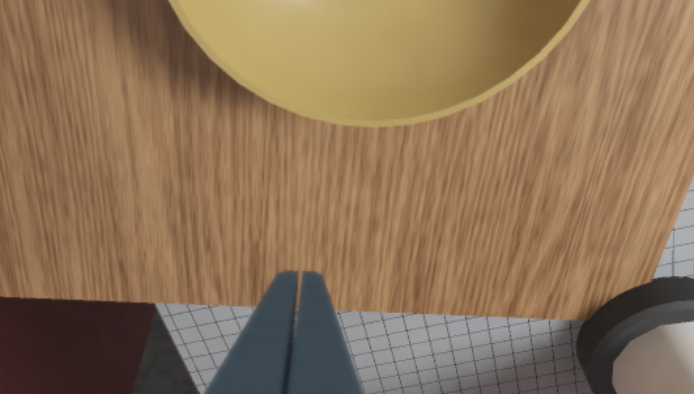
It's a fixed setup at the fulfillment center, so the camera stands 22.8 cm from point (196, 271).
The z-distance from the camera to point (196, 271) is 22.8 cm.
